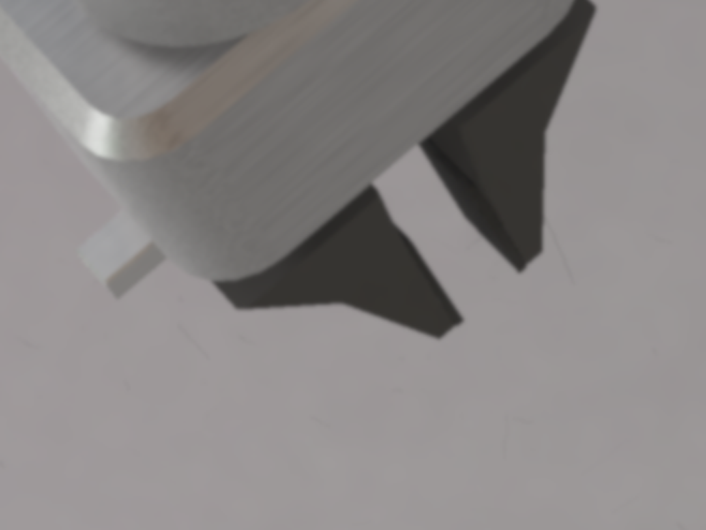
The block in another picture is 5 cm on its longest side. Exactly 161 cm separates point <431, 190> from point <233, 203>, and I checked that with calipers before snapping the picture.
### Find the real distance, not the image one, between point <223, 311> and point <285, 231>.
I get 152 cm.

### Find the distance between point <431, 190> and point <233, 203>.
Based on your figure, 161 cm.

